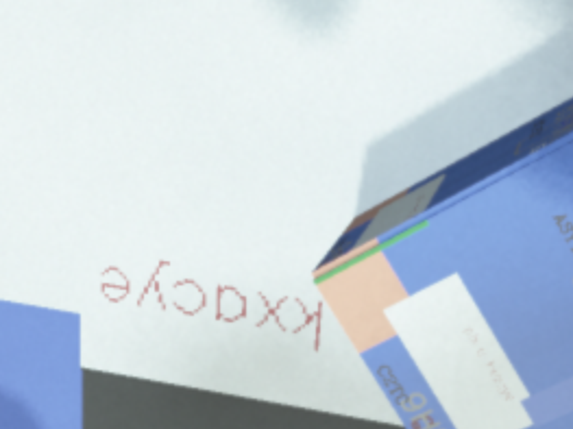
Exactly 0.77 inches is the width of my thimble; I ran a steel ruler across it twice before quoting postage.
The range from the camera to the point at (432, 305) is 7 inches.
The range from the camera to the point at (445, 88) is 8 inches.
